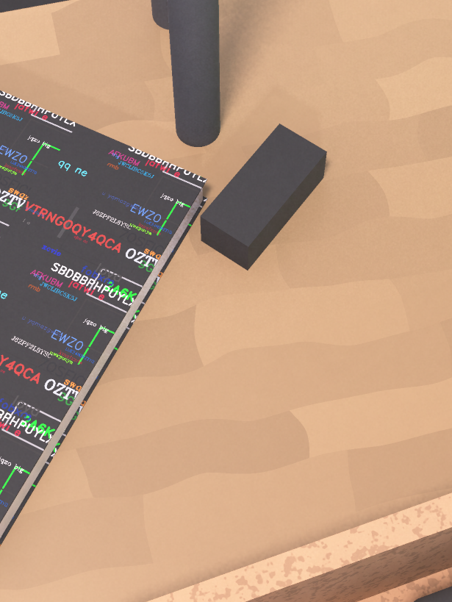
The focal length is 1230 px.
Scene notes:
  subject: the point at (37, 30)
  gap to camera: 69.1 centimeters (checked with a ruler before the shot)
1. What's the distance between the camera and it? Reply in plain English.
It's 69.1 centimeters away.
